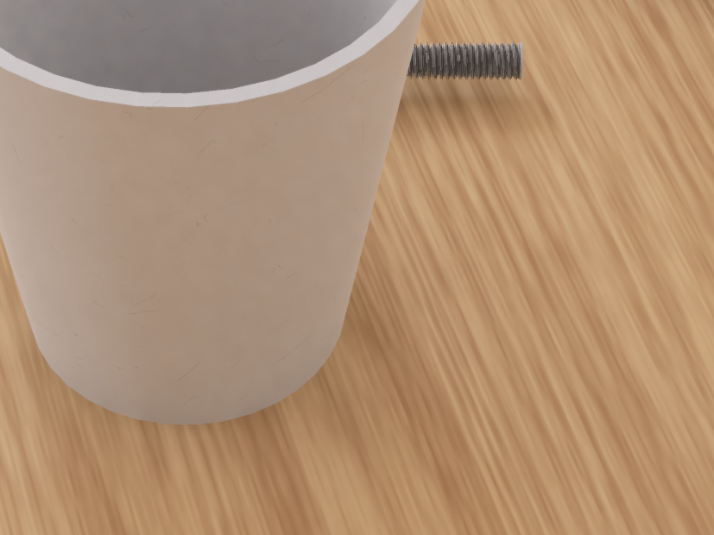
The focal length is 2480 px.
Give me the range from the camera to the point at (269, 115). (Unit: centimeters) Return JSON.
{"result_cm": 38}
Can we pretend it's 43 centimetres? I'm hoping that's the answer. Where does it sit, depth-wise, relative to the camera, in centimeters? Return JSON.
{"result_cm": 38}
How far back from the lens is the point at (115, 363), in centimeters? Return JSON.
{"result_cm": 44}
